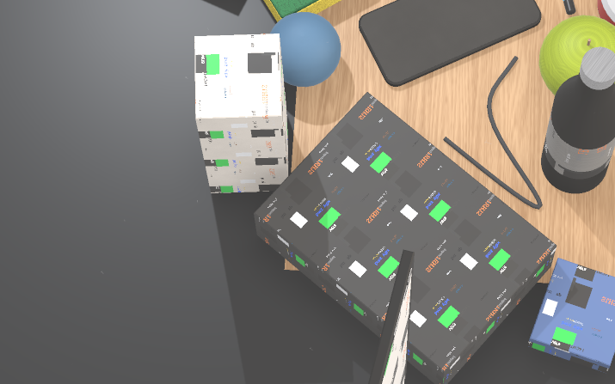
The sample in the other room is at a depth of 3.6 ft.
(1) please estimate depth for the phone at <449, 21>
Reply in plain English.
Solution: It's 6.6 ft away.
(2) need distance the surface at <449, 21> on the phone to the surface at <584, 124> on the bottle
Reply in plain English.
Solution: It comes to 0.8 ft.
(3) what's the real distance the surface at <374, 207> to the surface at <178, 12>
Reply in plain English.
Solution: About 0.9 ft apart.
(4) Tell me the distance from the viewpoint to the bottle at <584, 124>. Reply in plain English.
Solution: The depth is 6 ft.
